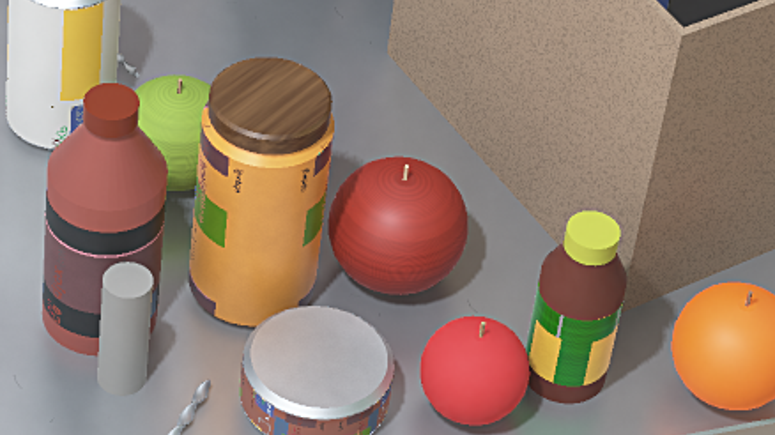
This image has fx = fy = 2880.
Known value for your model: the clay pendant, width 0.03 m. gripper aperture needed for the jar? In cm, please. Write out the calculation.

Distance from the camera ≈ 160.7 cm
Opposite edges: (198, 184), (324, 198)
Size in pixels = sqrt((324 - 198)^2 + (198 - 184)^2) = 127 px
True size = distance from the camera * size in pixels / focal length = 160.7 * 127 / 2880 = 7.1 cm
